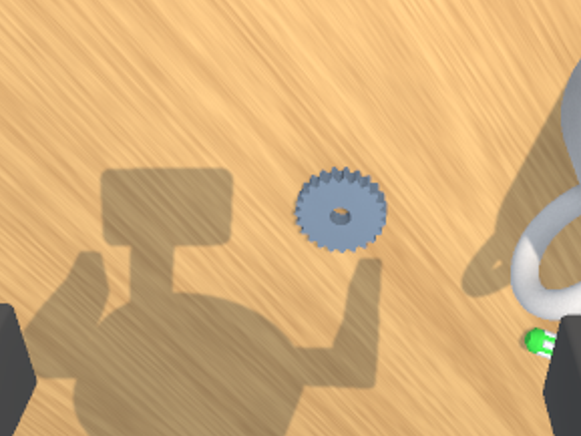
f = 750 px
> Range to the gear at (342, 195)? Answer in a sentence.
The depth is 29 cm.
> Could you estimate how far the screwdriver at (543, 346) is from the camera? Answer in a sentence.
The screwdriver at (543, 346) sits about 32 cm away.
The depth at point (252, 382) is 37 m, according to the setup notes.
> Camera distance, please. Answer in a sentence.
It looks closer to 37 cm, so I'd double-check that 37 m.
